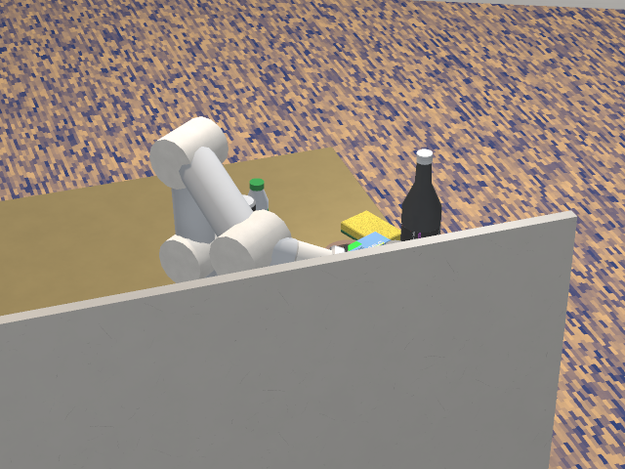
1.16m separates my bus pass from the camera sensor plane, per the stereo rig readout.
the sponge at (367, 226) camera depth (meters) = 3.2
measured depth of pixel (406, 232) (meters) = 2.96
